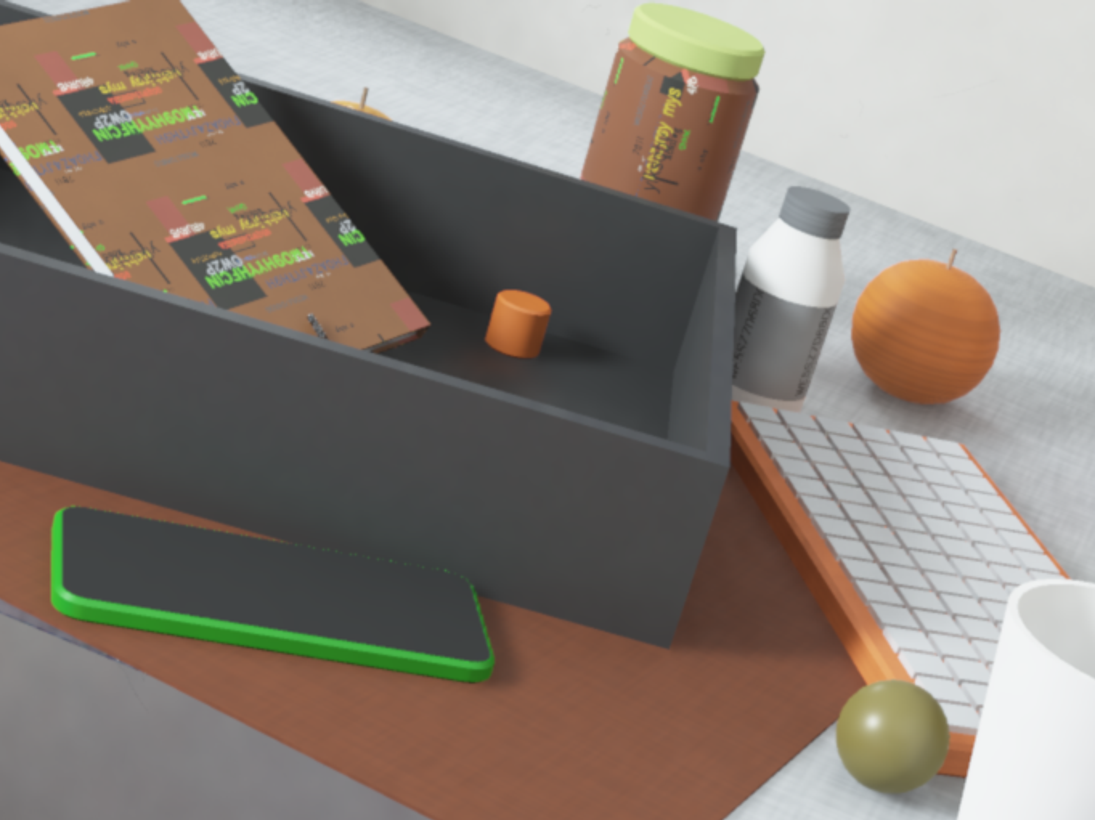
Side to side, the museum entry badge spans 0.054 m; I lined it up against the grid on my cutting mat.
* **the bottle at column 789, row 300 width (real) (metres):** 0.045
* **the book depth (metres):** 1.022
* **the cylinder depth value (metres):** 1.136
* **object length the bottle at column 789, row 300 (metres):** 0.1
